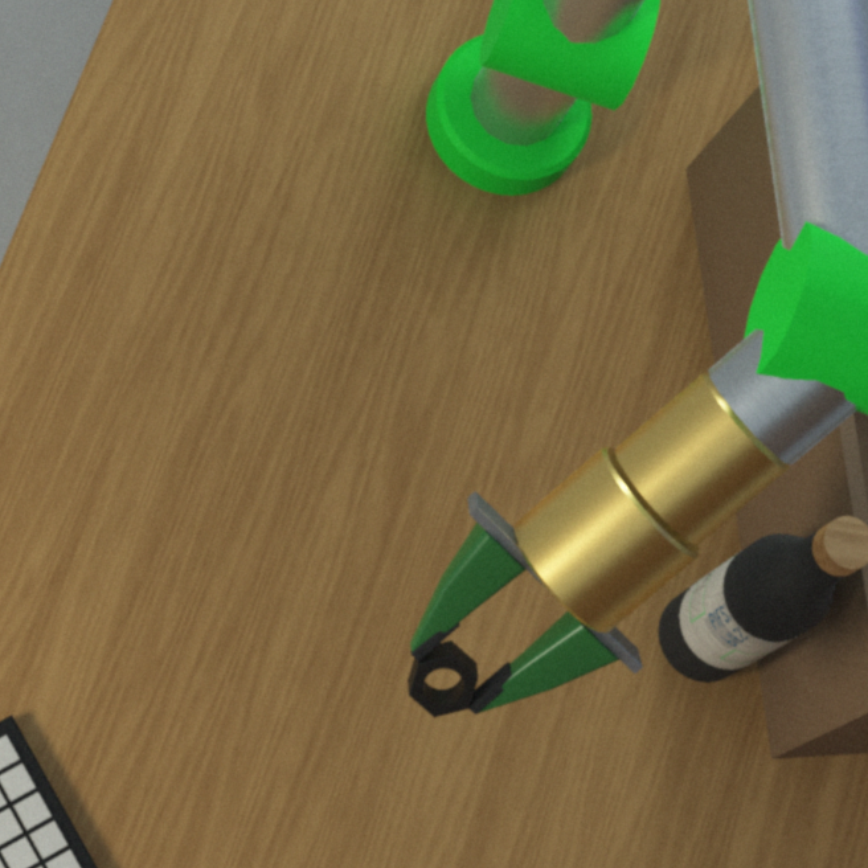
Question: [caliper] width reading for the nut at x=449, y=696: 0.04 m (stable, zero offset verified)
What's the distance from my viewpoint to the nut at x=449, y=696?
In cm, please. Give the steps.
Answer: Real size ≈ 4.0 cm (your figure)
Endpoints: (408, 688), (476, 670)
Size in pixels = √((476 - 408)² + (688 - 670)²) = 70 px
Focal length ≈ 2590 px
Distance = focal length × real size / size in pixels = 2590 × 4.0 / 70 = 148.0 cm
